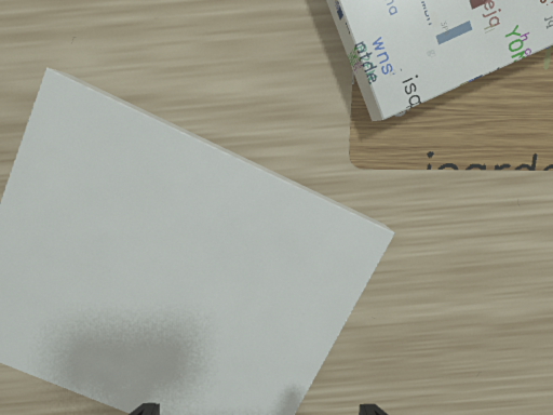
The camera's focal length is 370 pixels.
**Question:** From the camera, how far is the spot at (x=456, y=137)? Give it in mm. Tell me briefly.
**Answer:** The distance between the lens and the spot at (x=456, y=137) is 213 millimeters.

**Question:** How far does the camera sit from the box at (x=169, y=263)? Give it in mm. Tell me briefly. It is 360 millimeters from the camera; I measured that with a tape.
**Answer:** The box at (x=169, y=263) is at a depth of 360 millimeters.

